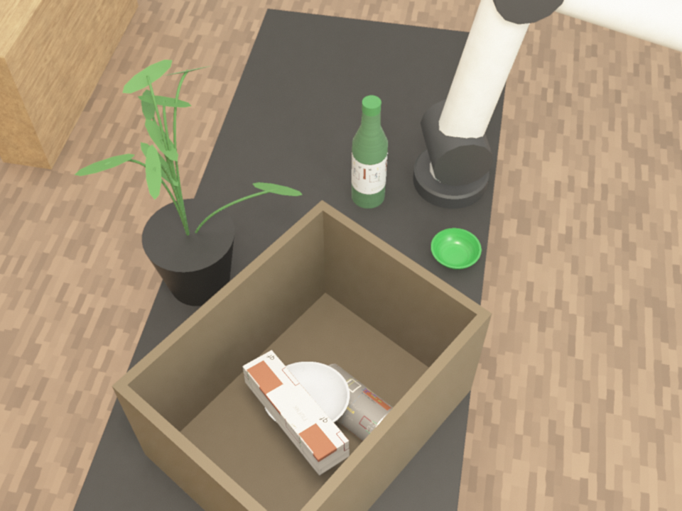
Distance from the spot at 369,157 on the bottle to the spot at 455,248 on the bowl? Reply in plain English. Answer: The Euclidean distance from the spot at 455,248 on the bowl to the spot at 369,157 on the bottle measures 22 cm.
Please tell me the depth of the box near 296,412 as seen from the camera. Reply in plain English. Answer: Measured from the camera, the box near 296,412 is 110 cm away.
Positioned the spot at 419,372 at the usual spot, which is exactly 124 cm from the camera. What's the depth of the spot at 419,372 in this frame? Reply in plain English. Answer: The spot at 419,372 is at a depth of 124 cm.
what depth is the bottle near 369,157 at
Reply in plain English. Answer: The bottle near 369,157 has a depth from the camera of 132 cm.
